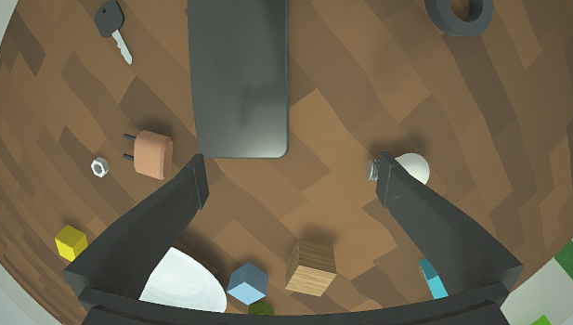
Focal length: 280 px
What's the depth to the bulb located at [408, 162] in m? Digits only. 0.193
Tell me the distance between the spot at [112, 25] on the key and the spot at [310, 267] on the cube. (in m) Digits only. 0.26
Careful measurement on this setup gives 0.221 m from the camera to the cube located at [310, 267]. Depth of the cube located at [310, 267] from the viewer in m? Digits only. 0.221
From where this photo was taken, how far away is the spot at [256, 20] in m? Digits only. 0.167
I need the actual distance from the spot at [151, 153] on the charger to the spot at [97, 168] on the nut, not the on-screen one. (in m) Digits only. 0.088
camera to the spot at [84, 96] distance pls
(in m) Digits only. 0.201
